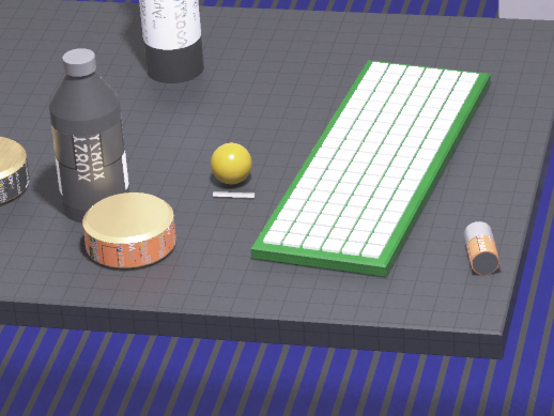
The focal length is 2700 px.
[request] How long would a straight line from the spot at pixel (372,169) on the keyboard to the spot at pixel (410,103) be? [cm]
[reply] 13cm
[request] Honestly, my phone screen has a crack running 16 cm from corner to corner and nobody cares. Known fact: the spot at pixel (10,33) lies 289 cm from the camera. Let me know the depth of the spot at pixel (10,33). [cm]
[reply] 289cm
